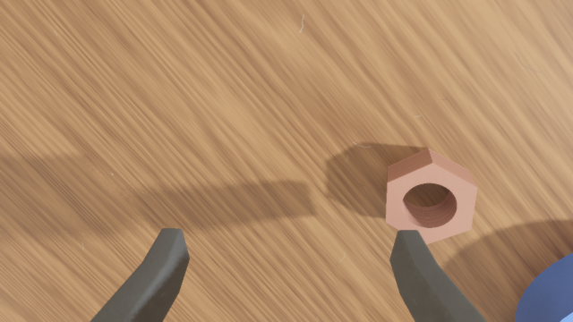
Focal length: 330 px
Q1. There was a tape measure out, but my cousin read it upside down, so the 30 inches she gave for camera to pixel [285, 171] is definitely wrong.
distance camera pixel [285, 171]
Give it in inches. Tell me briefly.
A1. Somewhere near 6.4 inches.

